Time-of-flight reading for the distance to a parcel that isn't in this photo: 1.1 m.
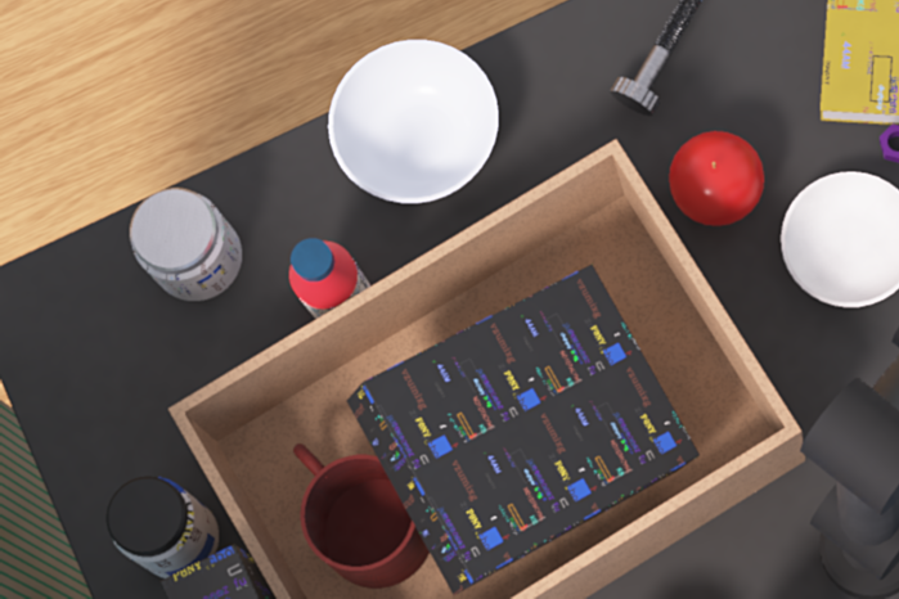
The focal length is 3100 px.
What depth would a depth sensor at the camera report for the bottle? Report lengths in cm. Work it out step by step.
True size ≈ 4.8 cm
Opposite edges: (294, 291), (349, 255)
Size in pixels = √((349 - 294)² + (291 - 255)²) = 66 px
Distance from the camera = focal length × true size / size in pixels = 3100 × 4.8 / 66 = 225.5 cm
